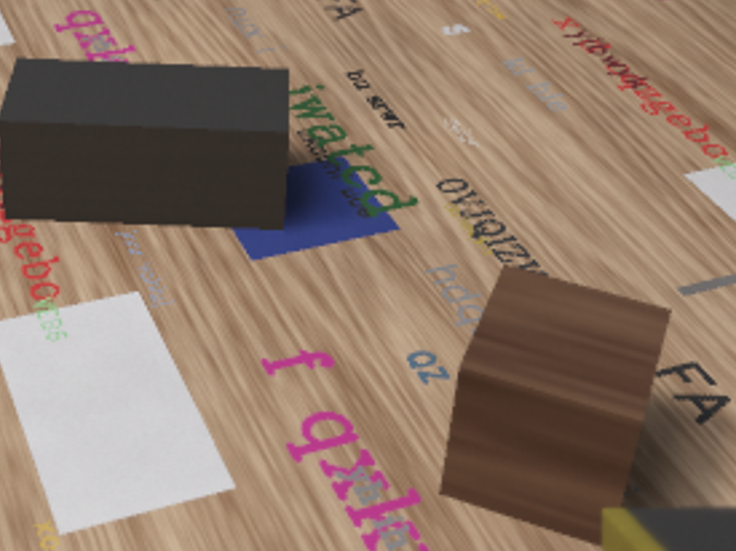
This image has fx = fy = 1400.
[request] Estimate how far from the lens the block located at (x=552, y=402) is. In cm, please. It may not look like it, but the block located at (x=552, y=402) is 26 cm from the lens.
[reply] 26
